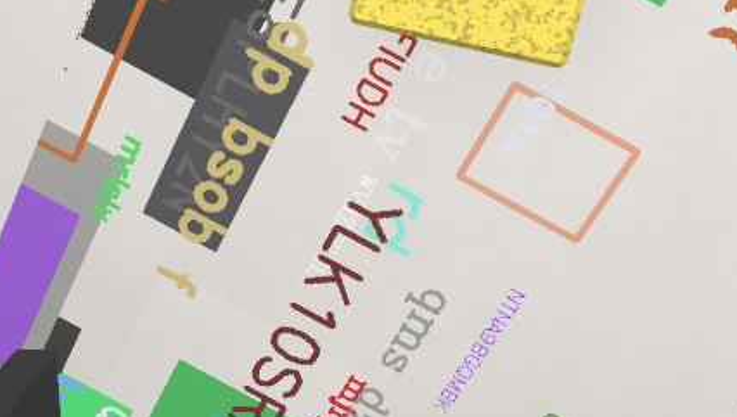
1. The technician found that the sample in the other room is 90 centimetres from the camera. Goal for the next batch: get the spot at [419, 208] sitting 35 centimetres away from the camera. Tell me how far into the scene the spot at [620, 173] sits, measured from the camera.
28.2 centimetres
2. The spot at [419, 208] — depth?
29.6 centimetres
